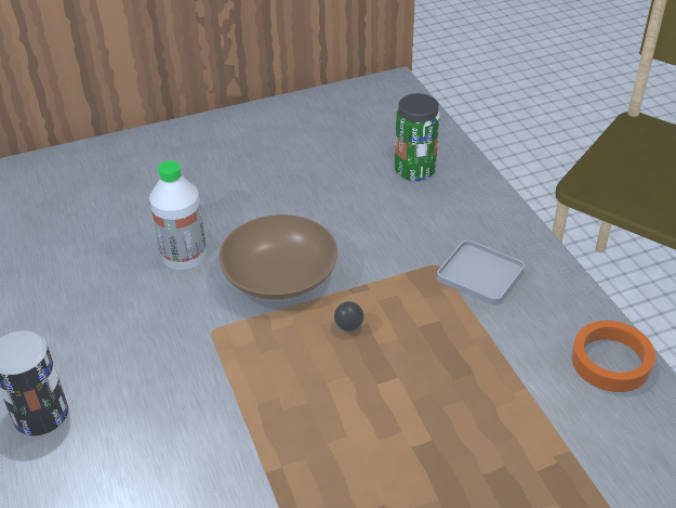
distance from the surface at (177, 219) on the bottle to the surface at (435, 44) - 2412mm
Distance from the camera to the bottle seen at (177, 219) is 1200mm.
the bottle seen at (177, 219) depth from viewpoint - 1200mm
